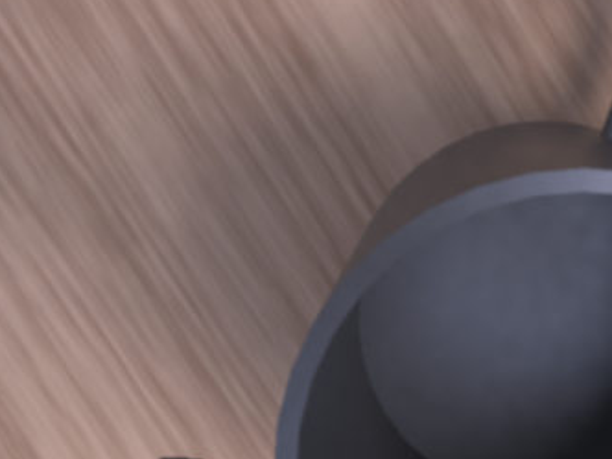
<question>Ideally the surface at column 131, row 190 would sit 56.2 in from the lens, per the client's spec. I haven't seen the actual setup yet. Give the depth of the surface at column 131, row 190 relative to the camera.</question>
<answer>9.4 in</answer>
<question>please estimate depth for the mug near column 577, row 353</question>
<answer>8.9 in</answer>
